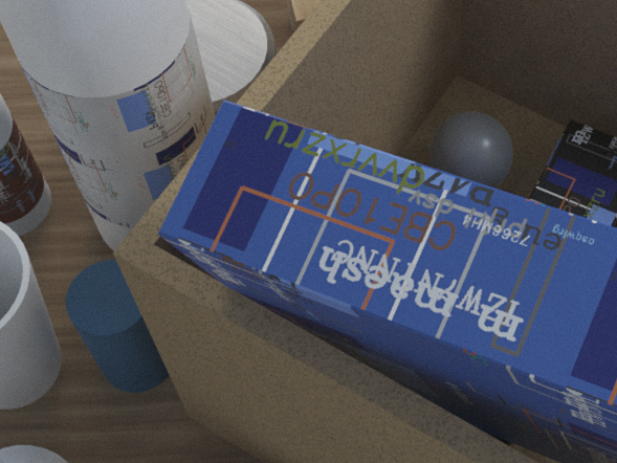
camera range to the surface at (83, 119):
49 centimeters.
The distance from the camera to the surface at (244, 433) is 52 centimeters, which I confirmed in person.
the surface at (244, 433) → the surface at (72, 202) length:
18.3 centimeters.
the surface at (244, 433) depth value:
52 centimeters.
